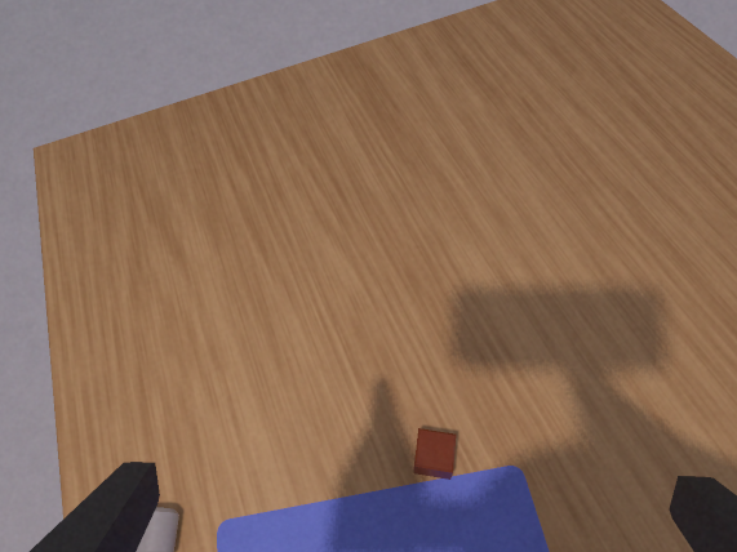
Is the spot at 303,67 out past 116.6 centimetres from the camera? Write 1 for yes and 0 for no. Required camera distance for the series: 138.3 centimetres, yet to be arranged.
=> 0.
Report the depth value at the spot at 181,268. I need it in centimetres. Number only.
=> 47.3
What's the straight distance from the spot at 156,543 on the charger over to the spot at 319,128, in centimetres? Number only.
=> 40.9
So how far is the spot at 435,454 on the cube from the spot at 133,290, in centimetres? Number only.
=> 29.9
